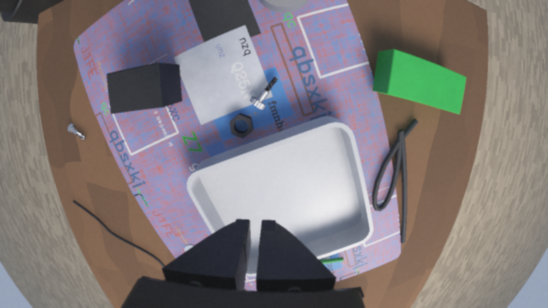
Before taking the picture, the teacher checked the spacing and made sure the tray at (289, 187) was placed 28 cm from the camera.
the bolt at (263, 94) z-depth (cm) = 24
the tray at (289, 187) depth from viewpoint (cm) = 28
